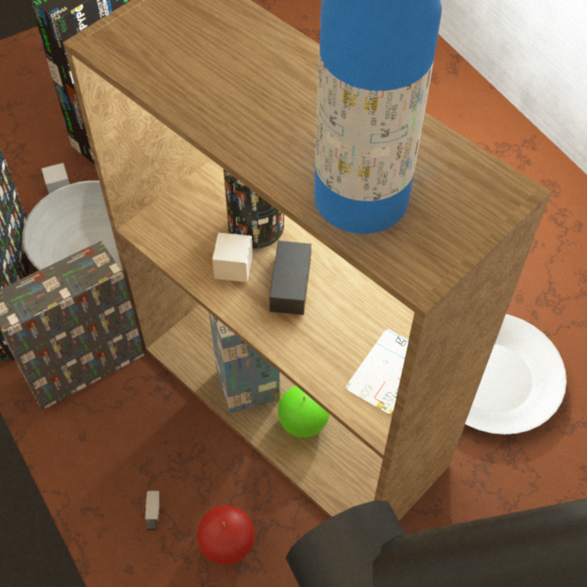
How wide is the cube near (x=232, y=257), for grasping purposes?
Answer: approximately 4.1cm
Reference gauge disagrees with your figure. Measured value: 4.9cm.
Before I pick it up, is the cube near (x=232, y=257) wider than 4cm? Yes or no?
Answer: yes
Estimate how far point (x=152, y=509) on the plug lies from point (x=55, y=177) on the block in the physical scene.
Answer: approximately 67.5cm
